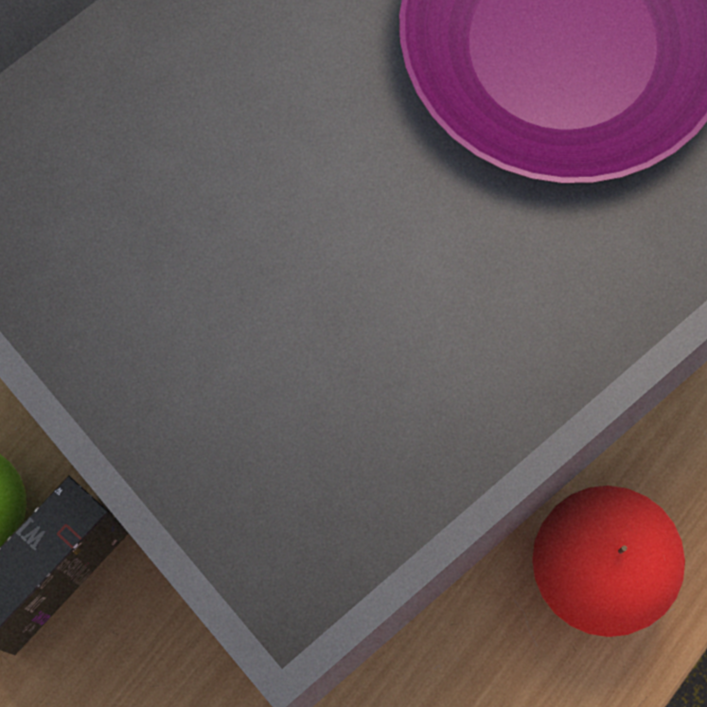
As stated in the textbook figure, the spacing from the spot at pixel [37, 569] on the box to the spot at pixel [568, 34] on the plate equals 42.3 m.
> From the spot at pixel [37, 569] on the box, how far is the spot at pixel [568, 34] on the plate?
42.3 m can't be right. It looks like about 42.3 centimeters.
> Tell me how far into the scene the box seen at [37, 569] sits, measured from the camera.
70.8 centimeters.
